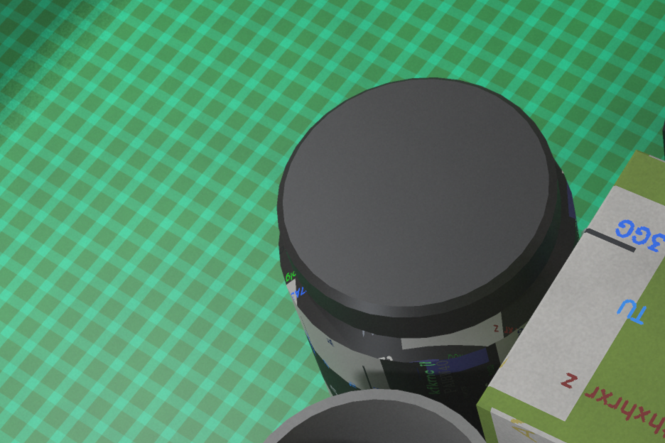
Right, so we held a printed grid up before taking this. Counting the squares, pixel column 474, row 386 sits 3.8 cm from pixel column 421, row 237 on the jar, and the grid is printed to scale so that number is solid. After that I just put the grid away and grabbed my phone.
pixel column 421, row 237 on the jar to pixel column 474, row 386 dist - 3.8 cm.
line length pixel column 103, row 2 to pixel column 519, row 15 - 12.9 cm.
